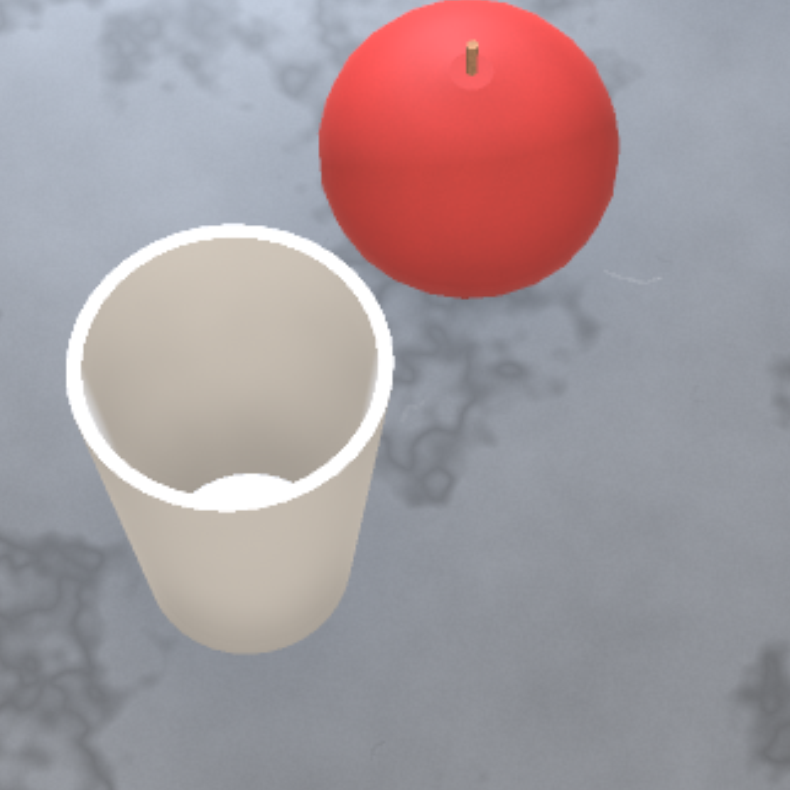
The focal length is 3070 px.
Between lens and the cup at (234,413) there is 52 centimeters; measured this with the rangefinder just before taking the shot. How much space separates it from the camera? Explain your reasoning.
Depth = 52.0 cm, as given
No estimate is needed, so the answer is 52.0 cm.
